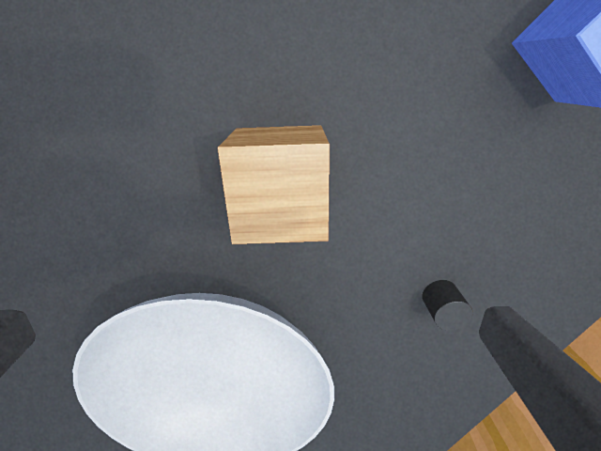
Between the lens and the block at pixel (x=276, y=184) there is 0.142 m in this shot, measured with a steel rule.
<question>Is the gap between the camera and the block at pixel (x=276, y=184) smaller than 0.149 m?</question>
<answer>yes</answer>
